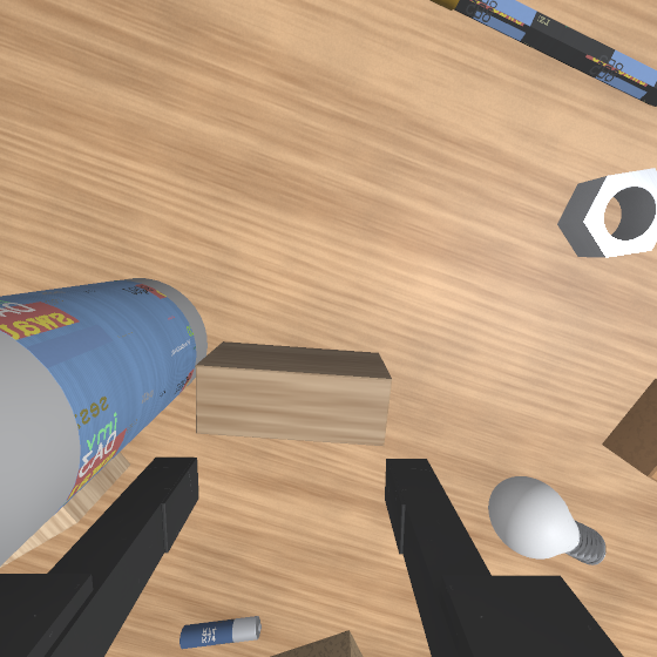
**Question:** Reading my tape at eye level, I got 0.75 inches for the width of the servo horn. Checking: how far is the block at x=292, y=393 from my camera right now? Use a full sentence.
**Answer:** The range from the camera to the block at x=292, y=393 is 5.4 inches.

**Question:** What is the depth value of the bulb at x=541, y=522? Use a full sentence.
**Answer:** The camera is separated from the bulb at x=541, y=522 by 6.1 inches.

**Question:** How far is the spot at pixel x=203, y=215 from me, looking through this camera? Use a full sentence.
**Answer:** The depth of the spot at pixel x=203, y=215 is 6.2 inches.

